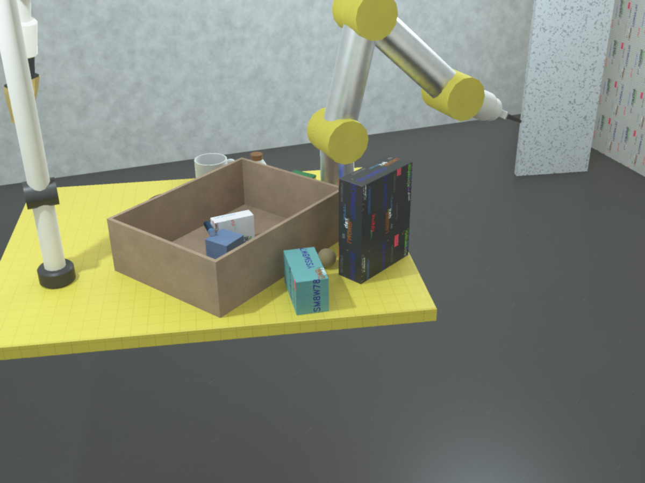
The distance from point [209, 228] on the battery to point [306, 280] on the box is 0.3 metres.
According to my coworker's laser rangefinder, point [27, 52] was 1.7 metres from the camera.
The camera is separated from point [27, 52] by 1.7 metres.
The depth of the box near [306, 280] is 1.4 metres.
